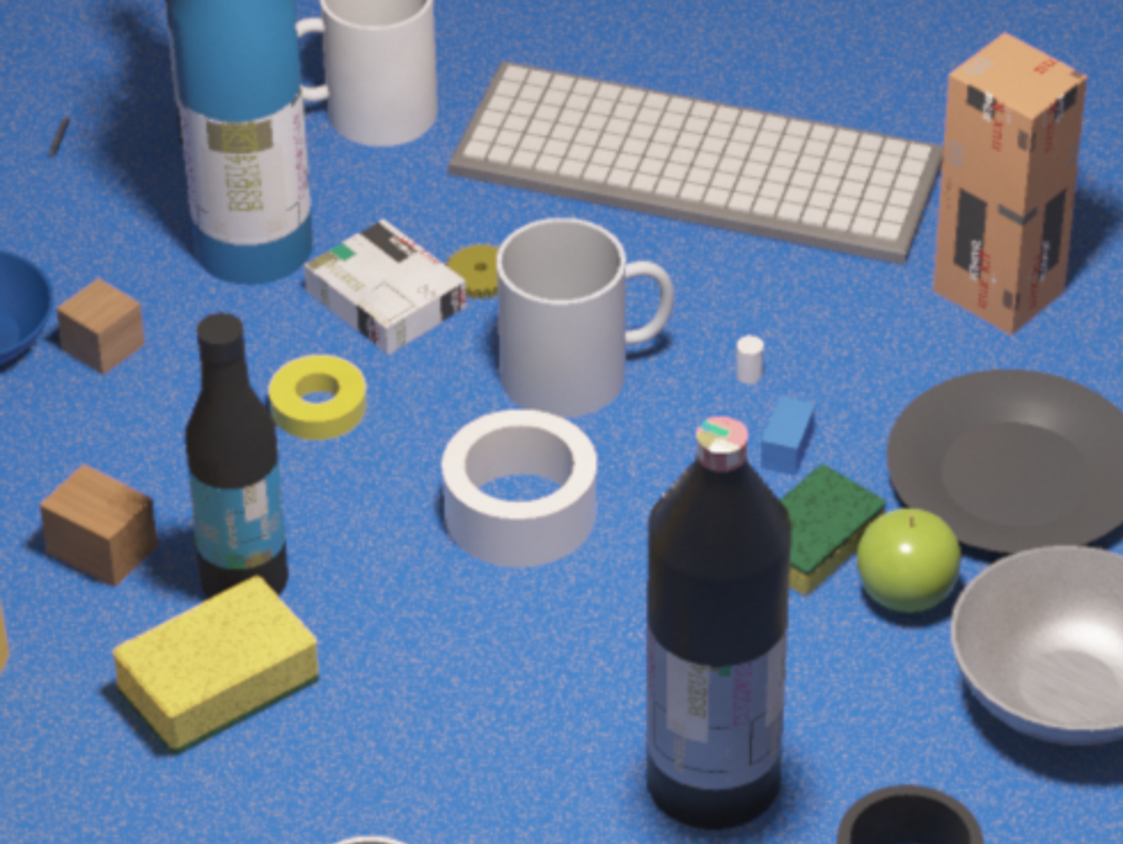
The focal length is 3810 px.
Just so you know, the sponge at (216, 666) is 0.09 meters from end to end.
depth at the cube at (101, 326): 2.03 meters.
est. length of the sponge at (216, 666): 0.09 meters.
